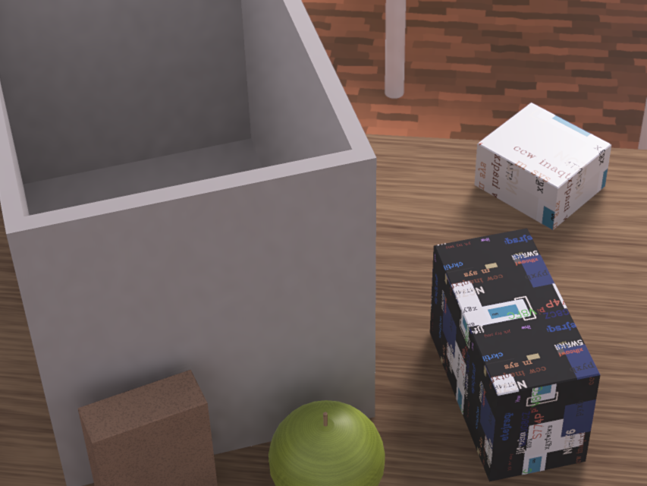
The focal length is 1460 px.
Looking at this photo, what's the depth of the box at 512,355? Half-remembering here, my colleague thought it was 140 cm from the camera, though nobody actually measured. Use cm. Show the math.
Actual size ≈ 15.2 cm
Opposite edges: (469, 239), (560, 466)
Size in the image = √((560 - 469)² + (466 - 239)²) = 245 px
Depth = focal length · actual size / size in the image = 1460 · 15.2 / 245 = 90.6 cm
